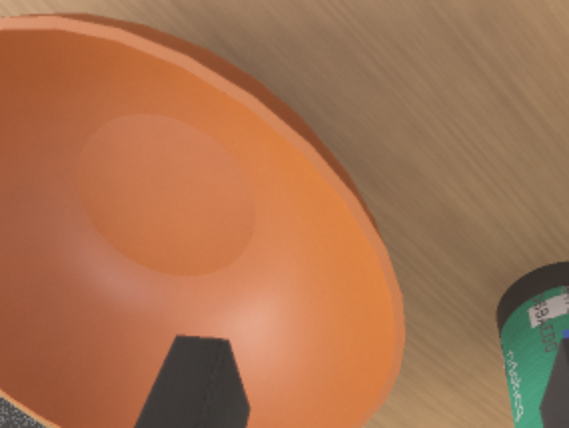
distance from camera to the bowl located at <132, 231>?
Roughly 23.9 cm.
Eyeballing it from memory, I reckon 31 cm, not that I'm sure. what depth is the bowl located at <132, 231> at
Roughly 23.9 cm.
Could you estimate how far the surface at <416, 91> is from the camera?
Roughly 18.3 cm.
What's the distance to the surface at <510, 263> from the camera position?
Roughly 22 cm.
